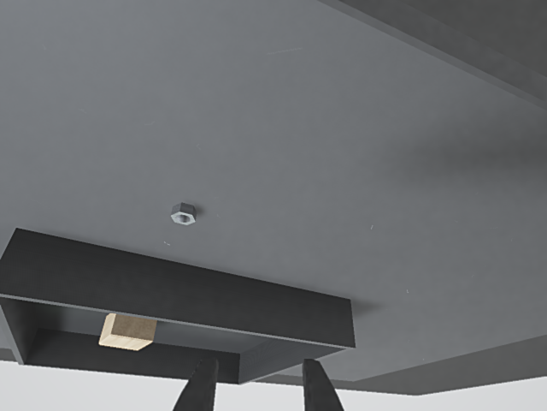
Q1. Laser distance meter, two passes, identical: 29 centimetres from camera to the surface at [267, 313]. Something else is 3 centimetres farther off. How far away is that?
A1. Going by the figure you gave, it's 32 centimetres.

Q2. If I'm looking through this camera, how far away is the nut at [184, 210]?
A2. Depth: 21 centimetres.

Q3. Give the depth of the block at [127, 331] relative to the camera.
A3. 35 centimetres from the camera.

